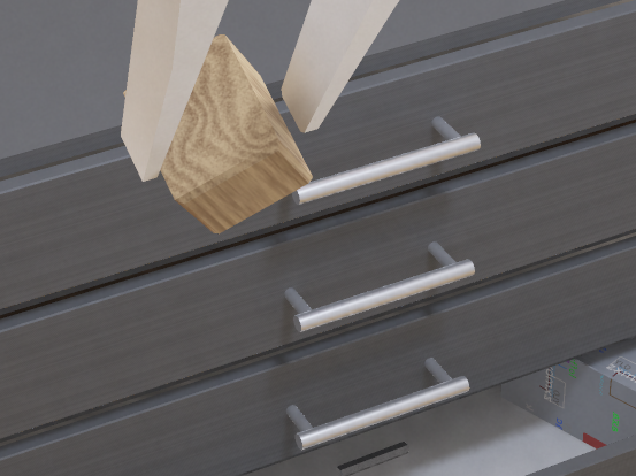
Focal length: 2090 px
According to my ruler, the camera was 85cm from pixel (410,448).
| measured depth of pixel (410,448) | 85cm. |
